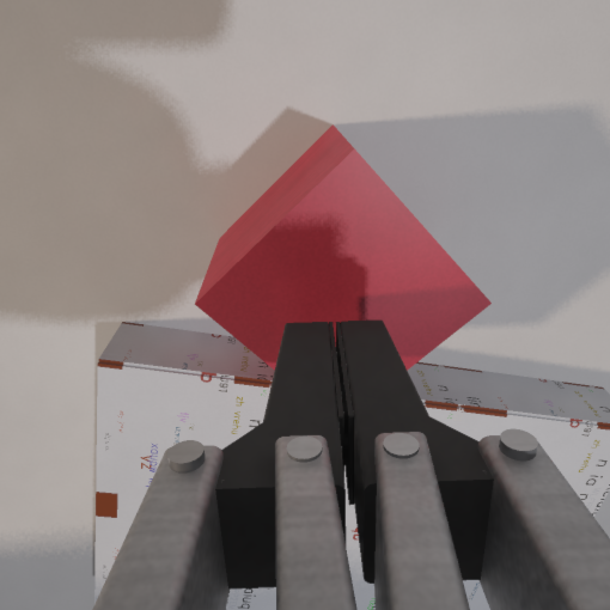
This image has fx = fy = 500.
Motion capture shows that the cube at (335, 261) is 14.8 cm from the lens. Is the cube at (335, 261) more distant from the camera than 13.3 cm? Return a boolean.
True

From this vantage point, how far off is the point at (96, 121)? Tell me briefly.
The camera depth at the point at (96, 121) is 19 cm.

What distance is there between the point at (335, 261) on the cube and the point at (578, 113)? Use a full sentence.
The segment joining the point at (335, 261) on the cube and the point at (578, 113) has a length of 12.7 cm.

